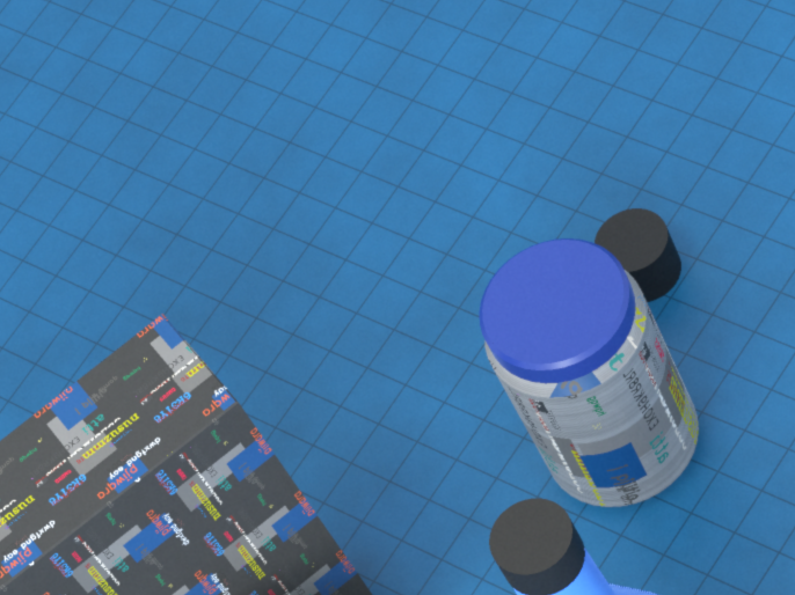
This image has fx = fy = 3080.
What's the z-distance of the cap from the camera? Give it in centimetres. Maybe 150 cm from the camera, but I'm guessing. 145 cm
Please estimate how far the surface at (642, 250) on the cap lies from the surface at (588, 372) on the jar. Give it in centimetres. 15 cm
